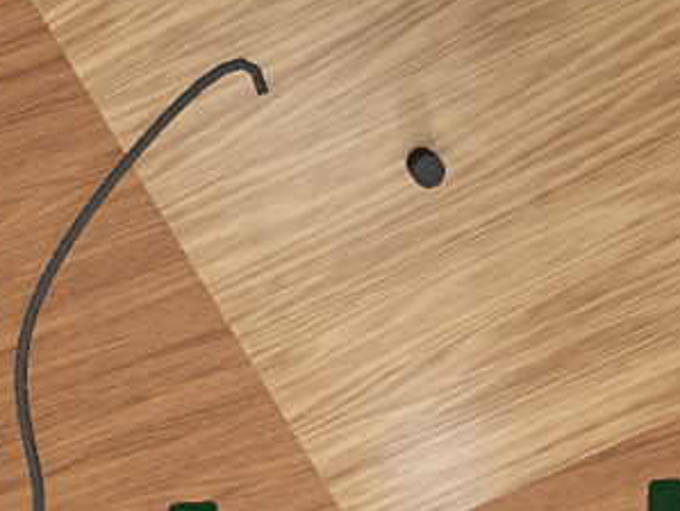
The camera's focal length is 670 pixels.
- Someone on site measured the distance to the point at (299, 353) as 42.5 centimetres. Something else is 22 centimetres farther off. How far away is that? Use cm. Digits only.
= 64.5
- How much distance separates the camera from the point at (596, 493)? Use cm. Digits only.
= 46.1
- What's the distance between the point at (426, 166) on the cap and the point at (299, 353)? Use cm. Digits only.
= 14.6
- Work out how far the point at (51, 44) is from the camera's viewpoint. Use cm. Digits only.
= 36.4
